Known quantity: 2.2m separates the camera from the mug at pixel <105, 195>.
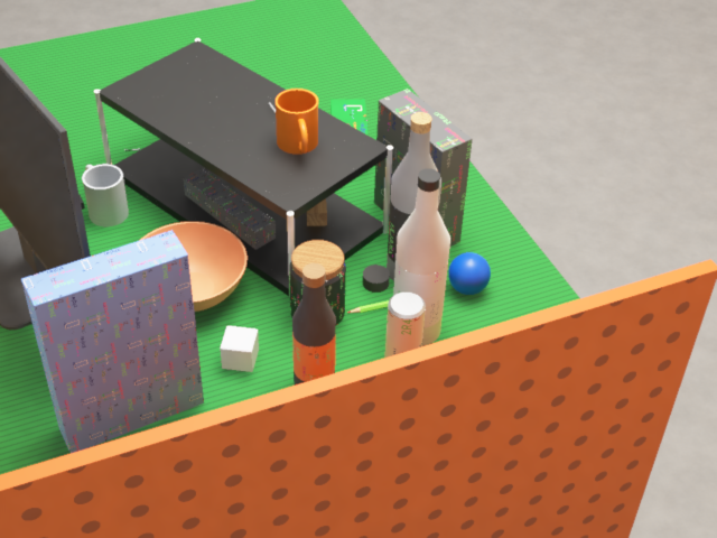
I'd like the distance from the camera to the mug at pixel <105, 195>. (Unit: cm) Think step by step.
Depth ≈ 220.0 cm (as stated)
There's nothing to calculate: the depth is 220.0 cm.
